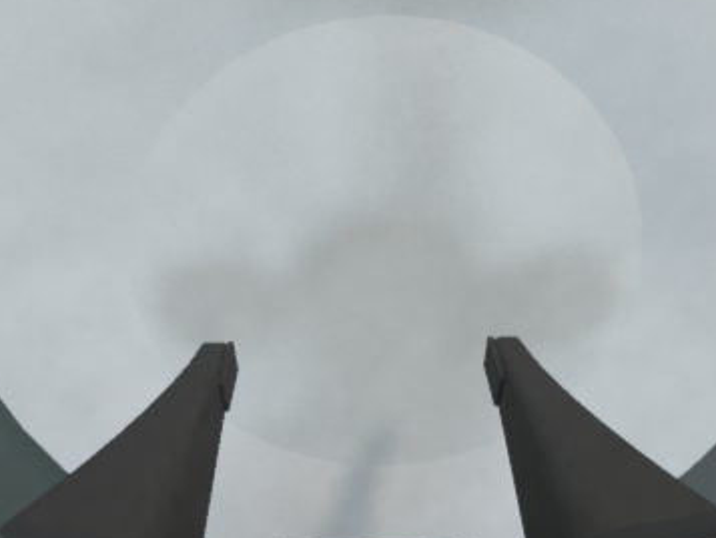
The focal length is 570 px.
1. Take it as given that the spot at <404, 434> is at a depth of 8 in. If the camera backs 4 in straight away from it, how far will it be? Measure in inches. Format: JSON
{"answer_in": 12}
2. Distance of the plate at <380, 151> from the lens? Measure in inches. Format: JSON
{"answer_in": 6}
